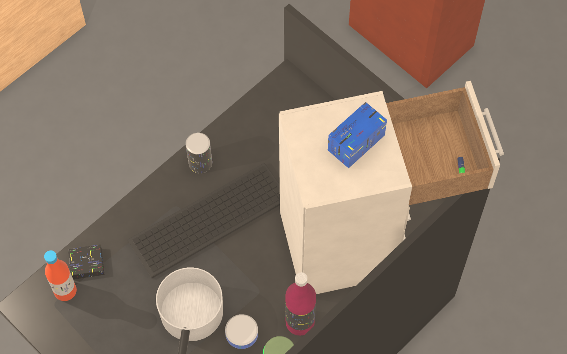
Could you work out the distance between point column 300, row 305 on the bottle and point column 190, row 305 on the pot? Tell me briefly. I get 0.4 m.
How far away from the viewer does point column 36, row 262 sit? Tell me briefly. About 4 m from the camera.
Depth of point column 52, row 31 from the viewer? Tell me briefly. About 4.2 m.
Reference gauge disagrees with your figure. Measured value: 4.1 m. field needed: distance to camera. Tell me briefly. The camera is 4.1 m from point column 52, row 31.
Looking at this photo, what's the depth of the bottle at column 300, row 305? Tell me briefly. 2.9 m.
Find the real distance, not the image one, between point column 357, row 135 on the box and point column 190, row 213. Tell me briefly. I get 0.7 m.
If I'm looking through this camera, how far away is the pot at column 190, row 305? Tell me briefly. 3.1 m.
